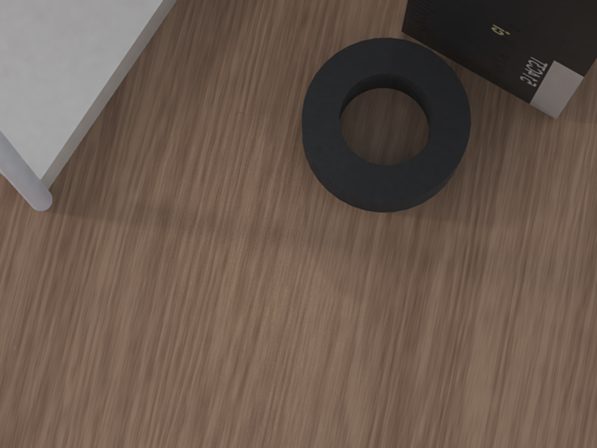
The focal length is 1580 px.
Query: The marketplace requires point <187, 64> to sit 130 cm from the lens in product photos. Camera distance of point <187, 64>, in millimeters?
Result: 560 mm
